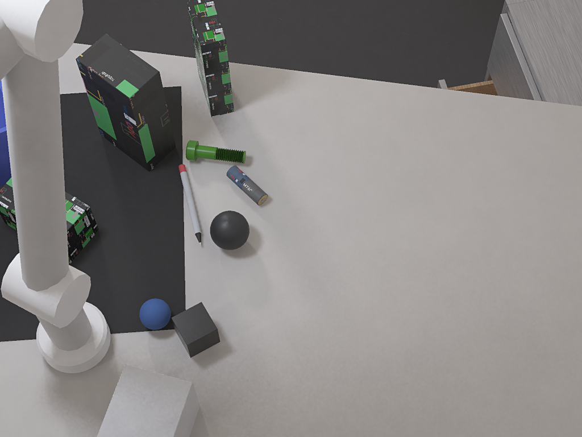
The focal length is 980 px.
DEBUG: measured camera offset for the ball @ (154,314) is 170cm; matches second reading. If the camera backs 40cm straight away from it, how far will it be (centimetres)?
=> That would be 210cm.
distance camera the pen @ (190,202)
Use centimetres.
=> That's 185.2cm.
